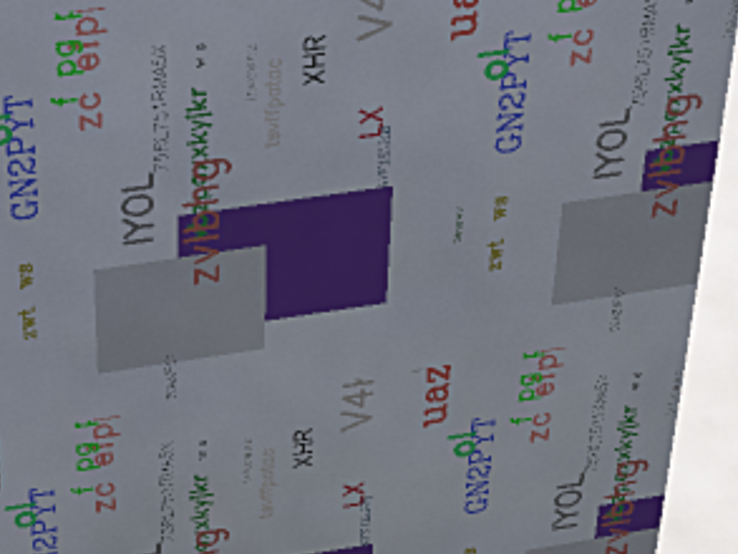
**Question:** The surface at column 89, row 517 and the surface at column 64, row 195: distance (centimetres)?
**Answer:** around 7.4 cm

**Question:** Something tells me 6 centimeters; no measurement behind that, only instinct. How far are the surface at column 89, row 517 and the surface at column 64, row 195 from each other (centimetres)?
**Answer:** around 7.4 cm

